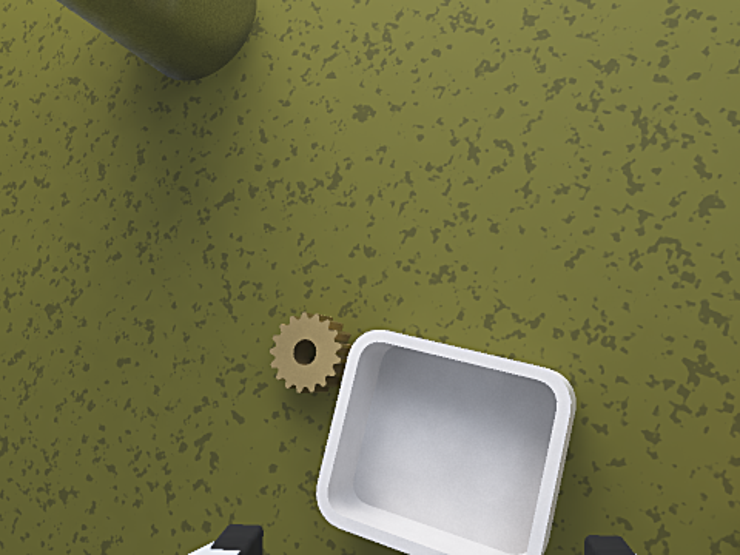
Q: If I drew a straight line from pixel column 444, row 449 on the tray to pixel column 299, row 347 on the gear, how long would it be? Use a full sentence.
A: A straight line from pixel column 444, row 449 on the tray to pixel column 299, row 347 on the gear would be 81 millimetres long.
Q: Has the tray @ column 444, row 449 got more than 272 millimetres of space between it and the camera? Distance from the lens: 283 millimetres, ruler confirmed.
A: Yes
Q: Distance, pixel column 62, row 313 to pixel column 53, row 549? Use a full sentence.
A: Measured in 3D, the distance from pixel column 62, row 313 to pixel column 53, row 549 is 134 millimetres.
